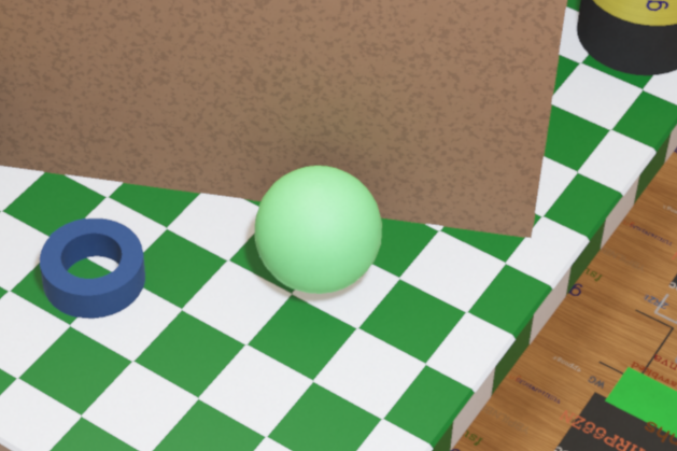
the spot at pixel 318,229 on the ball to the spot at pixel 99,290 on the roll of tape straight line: 4.7 inches
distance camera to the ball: 34.4 inches
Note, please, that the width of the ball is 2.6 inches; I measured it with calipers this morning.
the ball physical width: 2.6 inches
